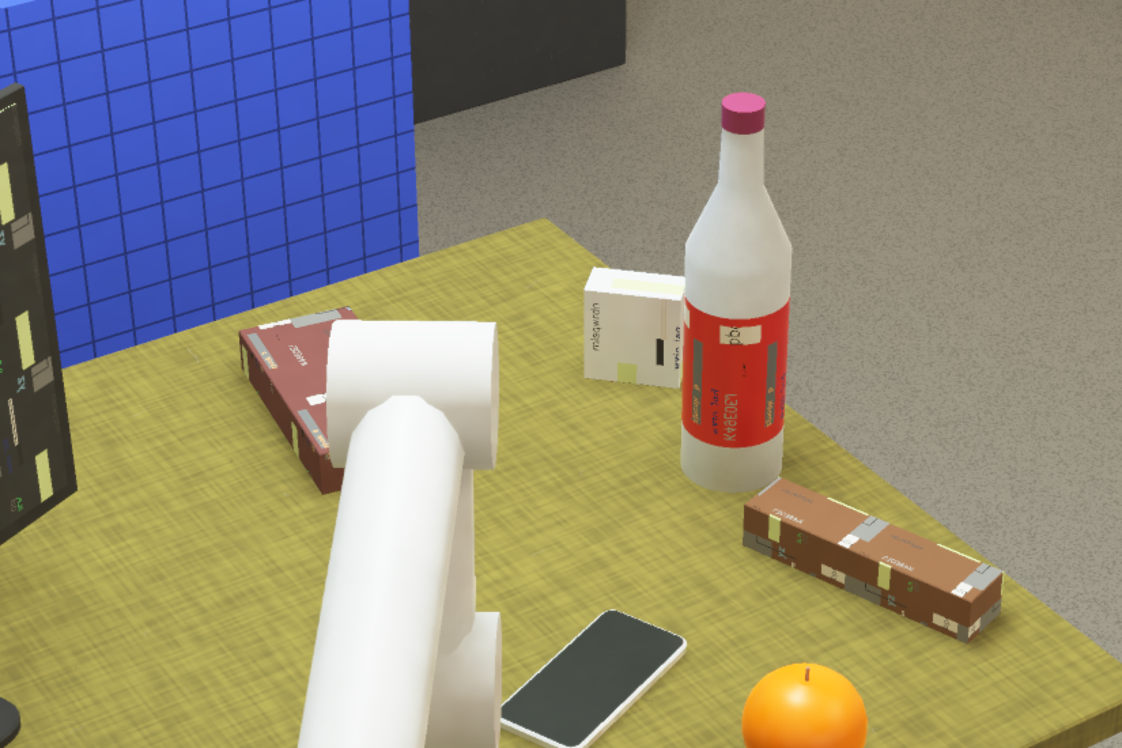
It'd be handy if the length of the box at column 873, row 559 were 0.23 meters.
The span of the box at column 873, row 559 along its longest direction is 0.2 meters.
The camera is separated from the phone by 1.78 meters.
